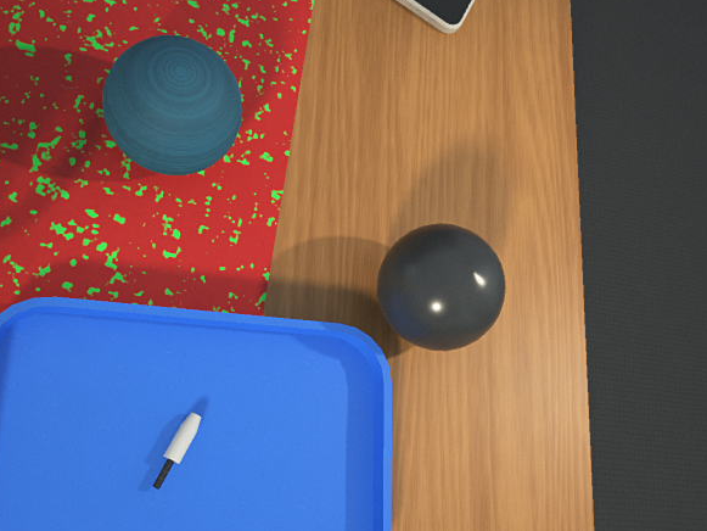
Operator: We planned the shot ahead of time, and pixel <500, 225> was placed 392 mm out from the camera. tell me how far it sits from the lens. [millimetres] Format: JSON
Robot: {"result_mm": 392}
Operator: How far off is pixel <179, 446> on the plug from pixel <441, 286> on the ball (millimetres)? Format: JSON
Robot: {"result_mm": 133}
